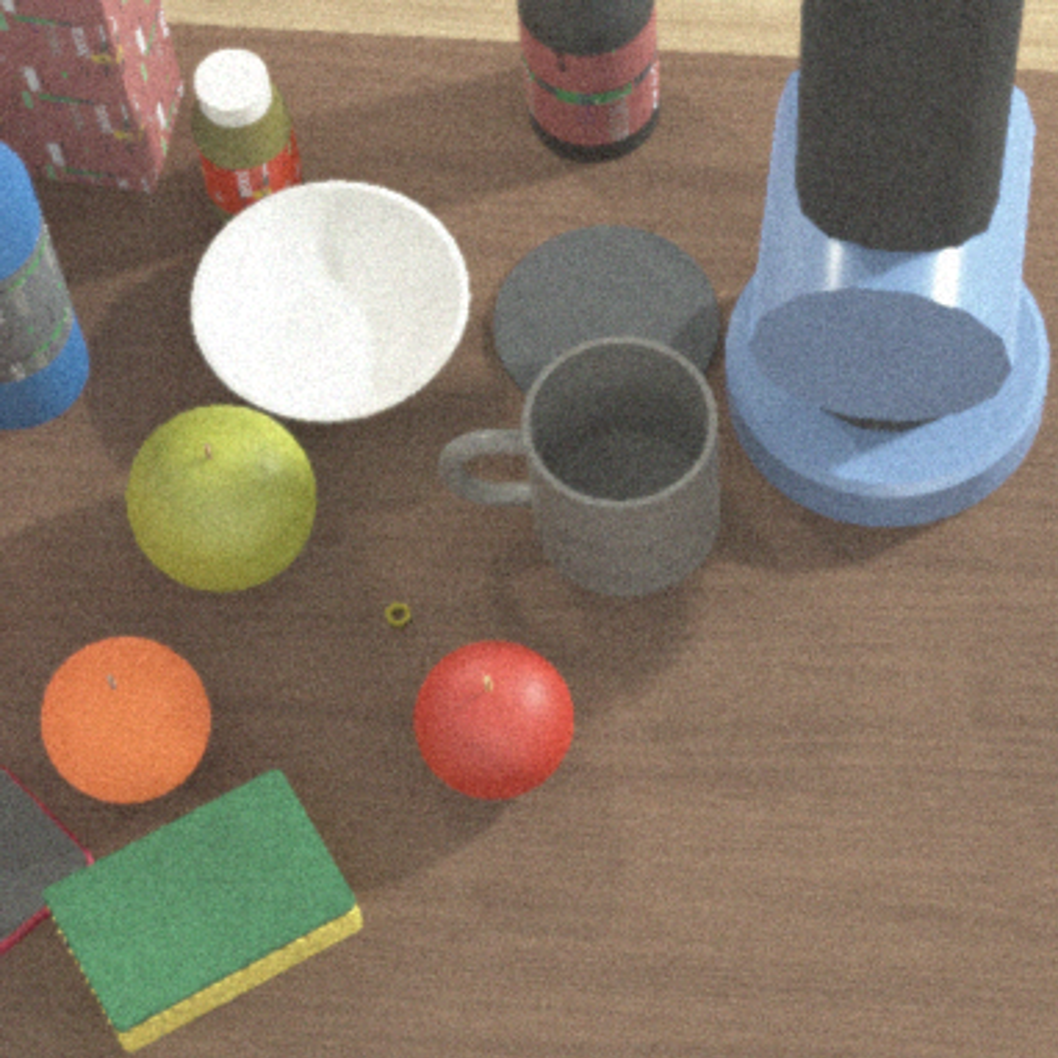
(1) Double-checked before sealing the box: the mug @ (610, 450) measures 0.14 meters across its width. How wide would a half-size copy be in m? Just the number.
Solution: 0.07
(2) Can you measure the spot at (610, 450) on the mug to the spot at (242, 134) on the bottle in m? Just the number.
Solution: 0.28
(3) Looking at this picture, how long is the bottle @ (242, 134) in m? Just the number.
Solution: 0.09
